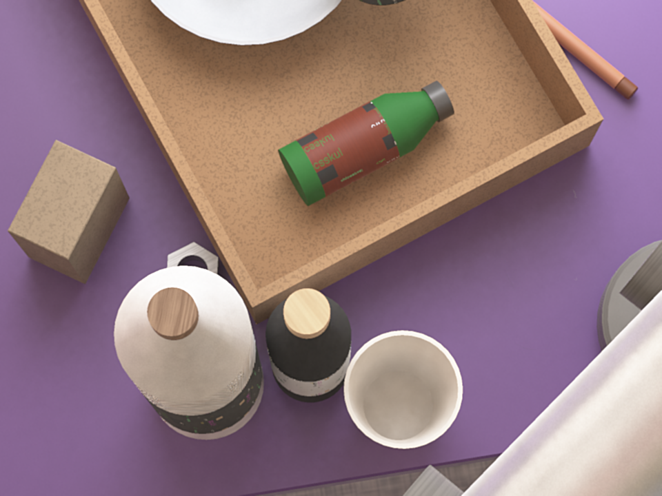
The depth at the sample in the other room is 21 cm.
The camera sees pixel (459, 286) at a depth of 138.8 cm.
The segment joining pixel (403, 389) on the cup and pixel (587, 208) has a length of 20.6 cm.
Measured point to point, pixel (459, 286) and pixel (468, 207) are 6.2 cm apart.
